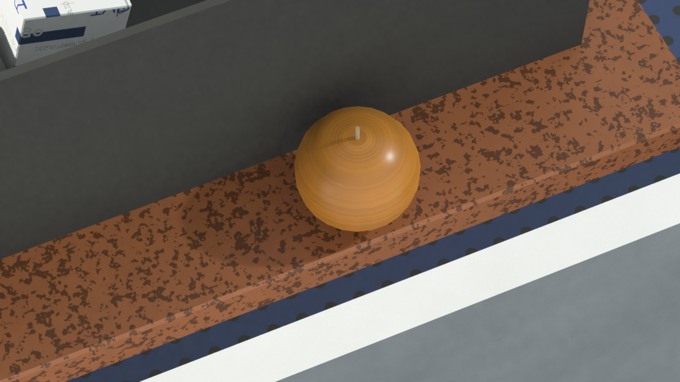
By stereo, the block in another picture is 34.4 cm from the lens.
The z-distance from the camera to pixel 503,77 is 112.2 cm.
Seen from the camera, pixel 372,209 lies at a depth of 101.9 cm.
